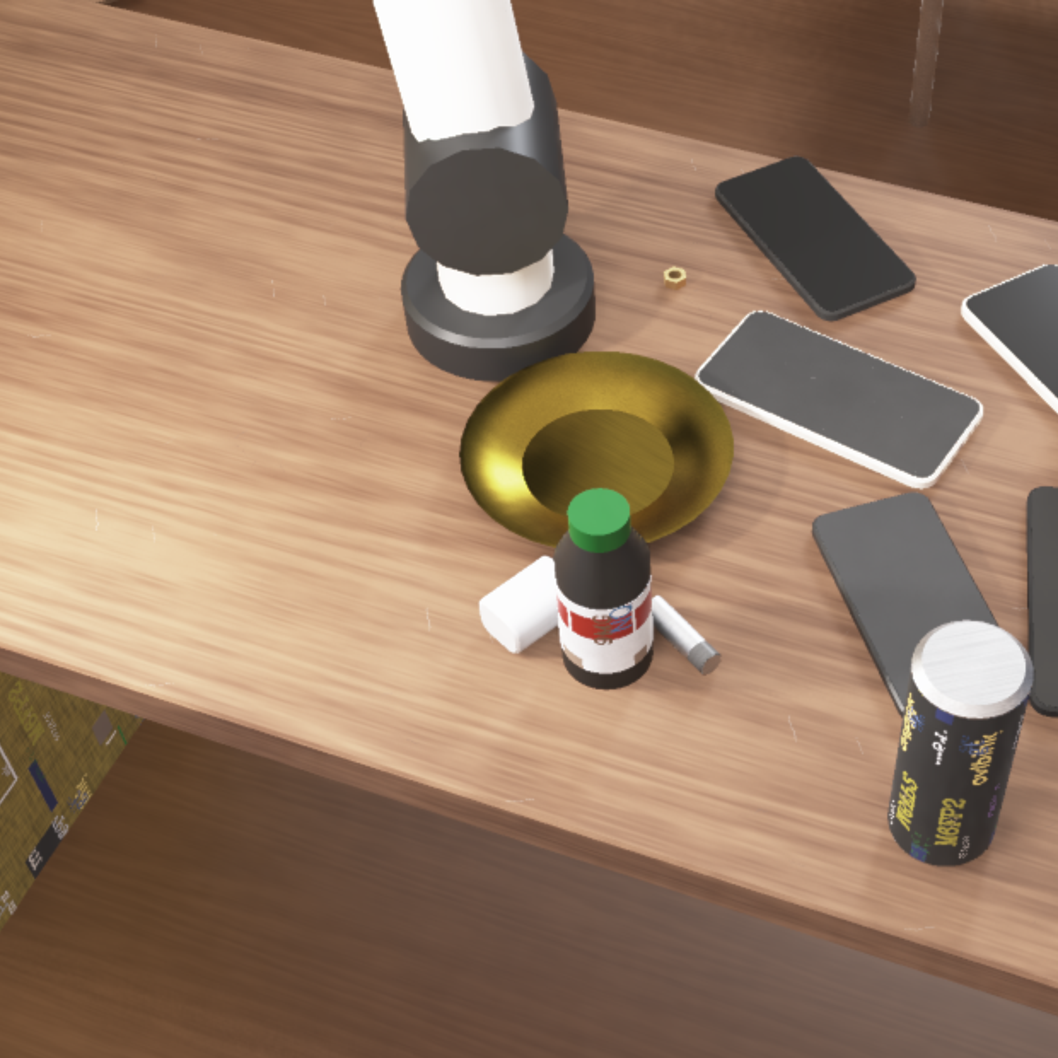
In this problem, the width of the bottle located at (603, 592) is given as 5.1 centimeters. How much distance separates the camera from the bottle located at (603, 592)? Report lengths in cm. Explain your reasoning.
Actual size ≈ 5.1 cm (as stated)
Edge pixels: (557, 592), (650, 585)
Size in the image = √((650 − 557)² + (592 − 585)²) = 93 px
Focal length ≈ 1800 px
Distance from the camera = focal length × actual size ÷ size in the image = 1800 × 5.1 ÷ 93 = 98.7 cm
